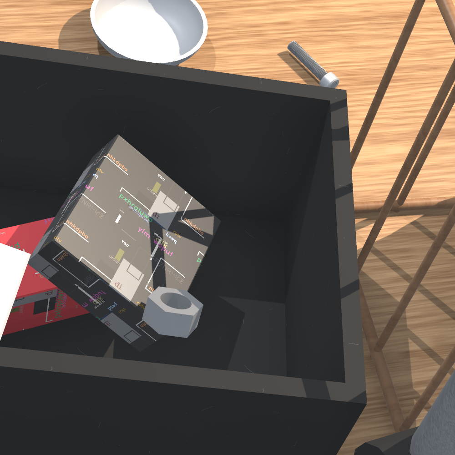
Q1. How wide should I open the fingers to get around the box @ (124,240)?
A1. 0.083 meters

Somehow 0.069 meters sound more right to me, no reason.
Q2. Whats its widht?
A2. 0.083 meters

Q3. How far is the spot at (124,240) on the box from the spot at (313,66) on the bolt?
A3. 0.267 meters

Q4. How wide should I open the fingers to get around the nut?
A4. 0.028 meters

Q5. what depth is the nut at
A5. 0.595 meters

